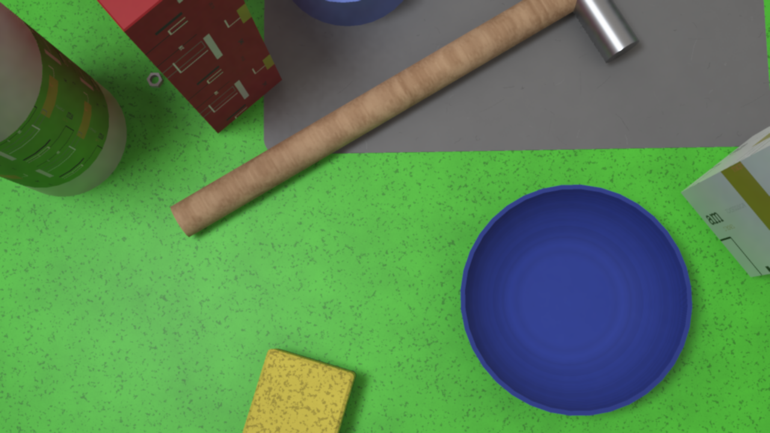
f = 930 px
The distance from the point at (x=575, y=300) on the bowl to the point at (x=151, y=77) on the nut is 13in.
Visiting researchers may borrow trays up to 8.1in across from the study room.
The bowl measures 6in across.
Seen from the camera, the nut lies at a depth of 26in.
